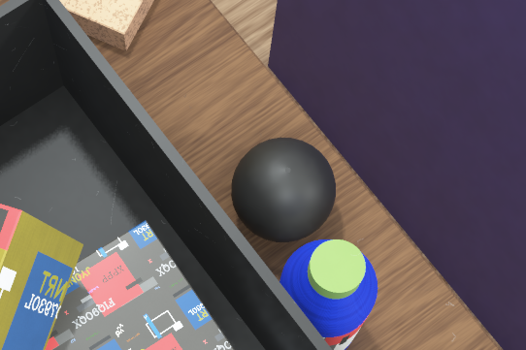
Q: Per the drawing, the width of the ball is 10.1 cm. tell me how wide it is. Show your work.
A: Physical size ≈ 10.1 cm, as given
No estimate is needed, so the answer is 10.1 cm.
